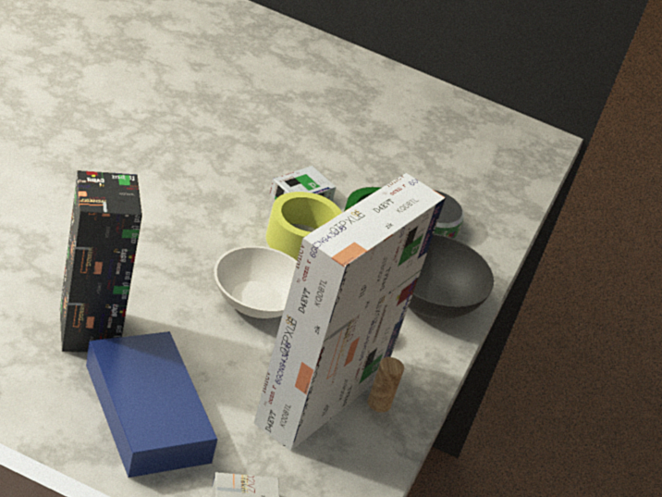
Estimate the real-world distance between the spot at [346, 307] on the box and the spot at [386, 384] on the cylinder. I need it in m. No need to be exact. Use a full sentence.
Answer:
The Euclidean distance from the spot at [346, 307] on the box to the spot at [386, 384] on the cylinder measures 0.2 m.
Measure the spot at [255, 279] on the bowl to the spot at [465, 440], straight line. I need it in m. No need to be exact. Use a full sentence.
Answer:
The vector from the spot at [255, 279] on the bowl to the spot at [465, 440] has a length of 1 m.
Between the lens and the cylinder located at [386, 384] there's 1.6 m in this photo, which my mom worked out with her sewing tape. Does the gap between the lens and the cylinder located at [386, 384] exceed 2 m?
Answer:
No
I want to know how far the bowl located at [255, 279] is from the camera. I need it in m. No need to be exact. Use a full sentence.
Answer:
Relative to the camera, the bowl located at [255, 279] sits at a depth of 1.8 m.
